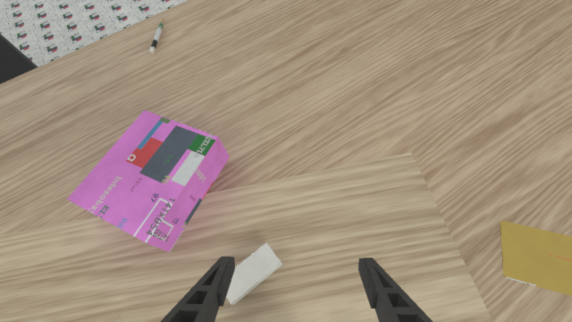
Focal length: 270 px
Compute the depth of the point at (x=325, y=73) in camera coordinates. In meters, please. About 0.382 meters.
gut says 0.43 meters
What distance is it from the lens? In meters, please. About 0.382 meters.
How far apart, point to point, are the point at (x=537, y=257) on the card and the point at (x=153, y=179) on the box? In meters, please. About 0.37 meters.
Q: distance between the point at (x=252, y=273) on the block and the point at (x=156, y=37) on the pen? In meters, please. About 0.42 meters.
